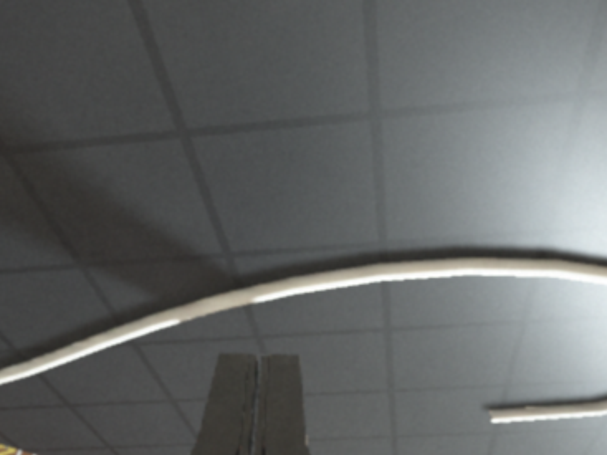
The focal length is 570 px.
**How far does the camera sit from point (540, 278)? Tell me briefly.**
Somewhere near 12.6 cm.

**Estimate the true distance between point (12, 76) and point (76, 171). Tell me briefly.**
The distance is about 2.1 cm.

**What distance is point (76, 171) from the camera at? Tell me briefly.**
Depth: 10.6 cm.

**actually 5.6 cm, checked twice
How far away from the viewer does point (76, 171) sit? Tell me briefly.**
The stated value is 5.6 cm.

